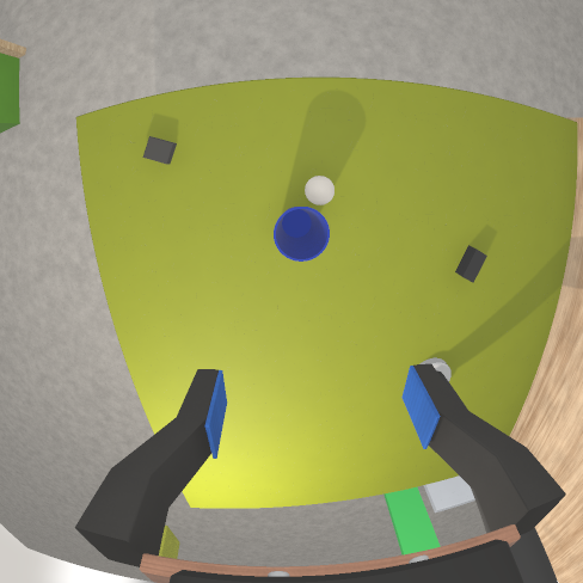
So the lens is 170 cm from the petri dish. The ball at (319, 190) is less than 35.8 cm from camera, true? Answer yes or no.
no
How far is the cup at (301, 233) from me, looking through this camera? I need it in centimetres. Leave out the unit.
48.8
